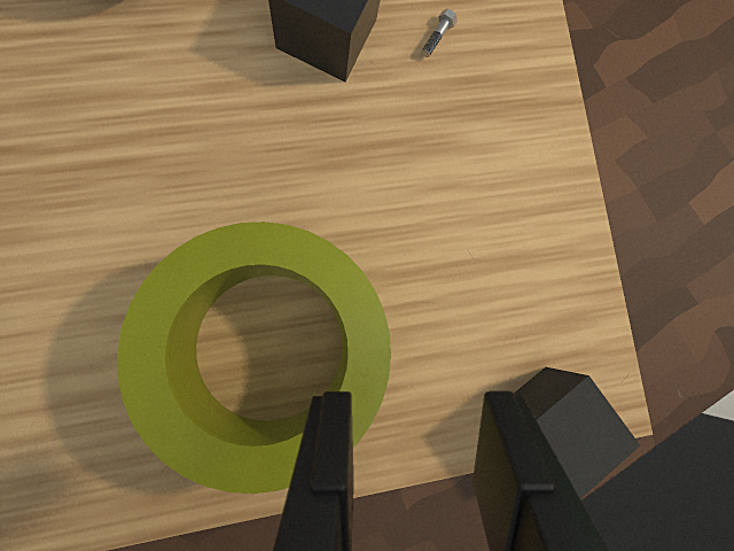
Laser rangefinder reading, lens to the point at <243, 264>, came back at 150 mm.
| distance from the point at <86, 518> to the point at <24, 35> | 198 mm |
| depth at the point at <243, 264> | 150 mm |
